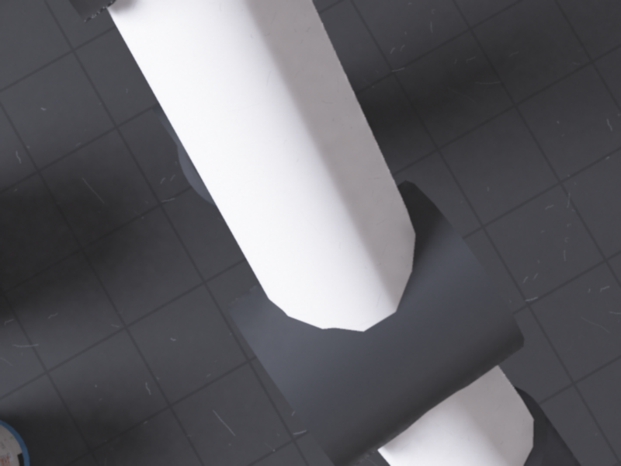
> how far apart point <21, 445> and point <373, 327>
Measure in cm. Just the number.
47.4
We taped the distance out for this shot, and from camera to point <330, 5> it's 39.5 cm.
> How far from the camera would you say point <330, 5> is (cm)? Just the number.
39.5
